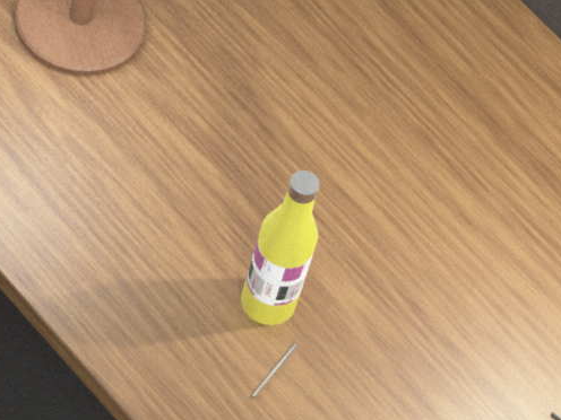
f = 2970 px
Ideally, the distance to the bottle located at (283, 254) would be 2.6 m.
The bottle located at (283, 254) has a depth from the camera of 3.08 m.
